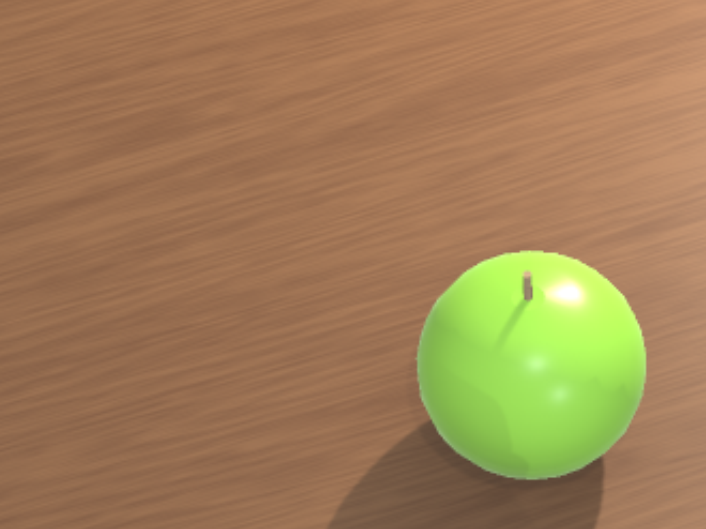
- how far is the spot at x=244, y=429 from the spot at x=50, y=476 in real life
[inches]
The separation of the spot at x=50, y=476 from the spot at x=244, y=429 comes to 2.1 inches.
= 2.1
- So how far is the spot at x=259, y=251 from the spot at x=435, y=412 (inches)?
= 3.9
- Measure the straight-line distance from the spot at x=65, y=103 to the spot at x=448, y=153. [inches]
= 4.4
